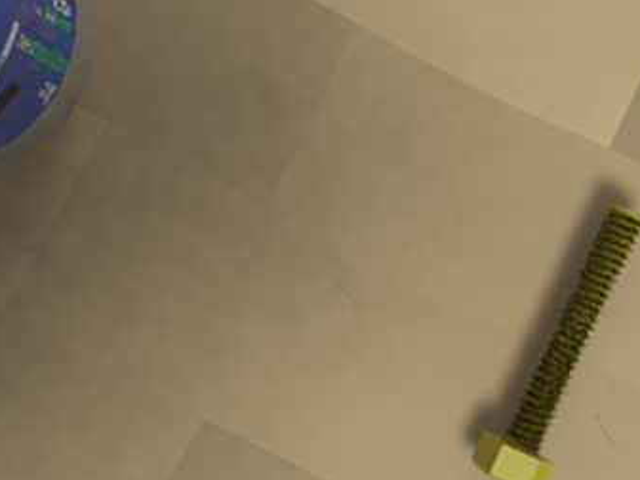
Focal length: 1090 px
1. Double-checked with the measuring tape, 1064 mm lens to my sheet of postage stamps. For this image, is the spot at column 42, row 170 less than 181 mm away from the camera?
no
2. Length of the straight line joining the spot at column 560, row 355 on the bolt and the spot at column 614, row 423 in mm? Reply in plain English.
Straight-line distance, the spot at column 560, row 355 on the bolt to the spot at column 614, row 423: 25 mm.
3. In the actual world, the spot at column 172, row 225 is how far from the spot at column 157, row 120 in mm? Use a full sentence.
Measured in 3D, the distance from the spot at column 172, row 225 to the spot at column 157, row 120 is 26 mm.
